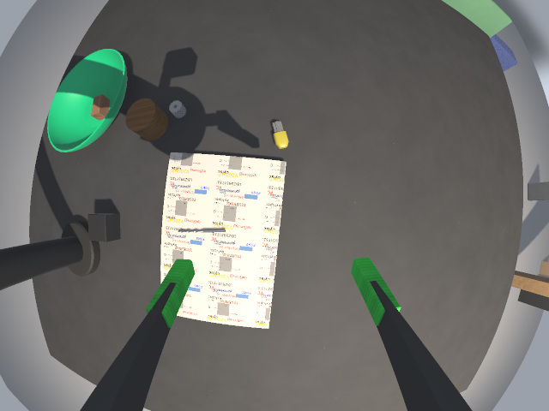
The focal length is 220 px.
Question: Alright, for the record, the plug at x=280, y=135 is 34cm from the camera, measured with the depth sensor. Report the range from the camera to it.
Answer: Depth: 34cm.

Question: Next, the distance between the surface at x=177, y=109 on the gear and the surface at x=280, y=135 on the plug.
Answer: It comes to 18.1cm.

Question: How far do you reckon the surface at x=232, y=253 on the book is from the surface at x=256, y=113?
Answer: Straight line: 23.7cm.

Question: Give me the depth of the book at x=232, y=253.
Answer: 33.4cm.

